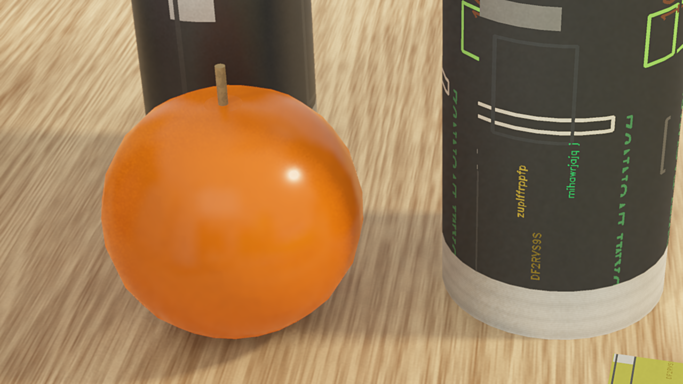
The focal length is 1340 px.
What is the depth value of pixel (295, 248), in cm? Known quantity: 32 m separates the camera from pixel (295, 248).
It looks closer to 31.6 cm, so I'd double-check that 32 m.

